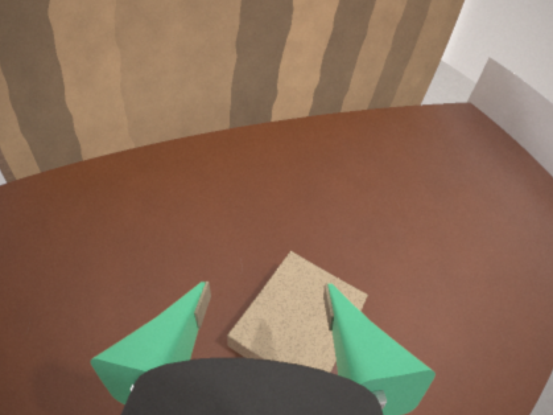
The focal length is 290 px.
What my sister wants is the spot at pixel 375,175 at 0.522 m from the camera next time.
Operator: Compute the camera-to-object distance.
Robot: 0.434 m
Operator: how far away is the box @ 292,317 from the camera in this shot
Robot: 0.23 m
